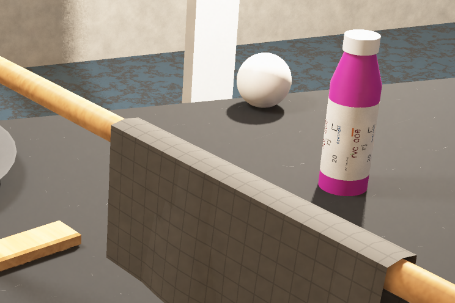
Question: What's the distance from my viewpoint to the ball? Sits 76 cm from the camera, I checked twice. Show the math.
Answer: Distance from the camera ≈ 76.0 cm (given)
So the depth is 76.0 cm.
